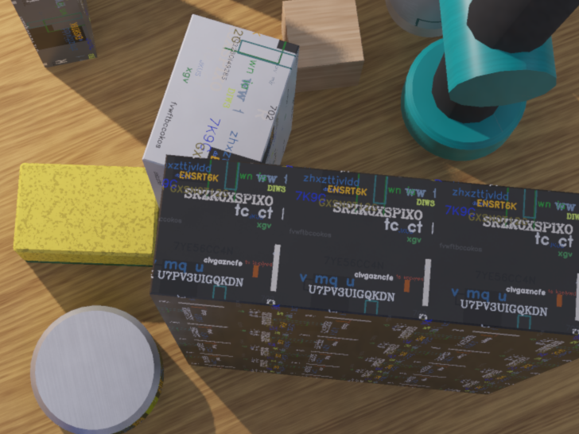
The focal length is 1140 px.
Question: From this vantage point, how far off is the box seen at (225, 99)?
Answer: ~64.3 centimetres

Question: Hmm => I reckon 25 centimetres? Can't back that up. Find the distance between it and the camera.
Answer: ~64.3 centimetres

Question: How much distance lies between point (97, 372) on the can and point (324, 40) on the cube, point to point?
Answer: ~26.7 centimetres

